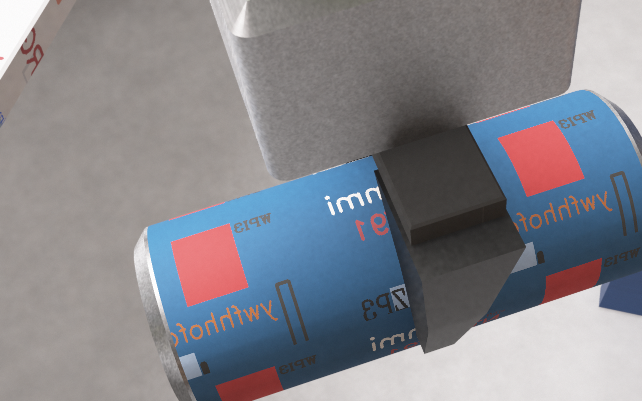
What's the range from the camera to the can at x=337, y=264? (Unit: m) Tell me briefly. Around 0.227m.
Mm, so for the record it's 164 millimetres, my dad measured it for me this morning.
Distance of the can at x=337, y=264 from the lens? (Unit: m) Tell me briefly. It's 0.164m away.
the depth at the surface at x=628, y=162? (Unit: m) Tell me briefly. It's 0.168m away.
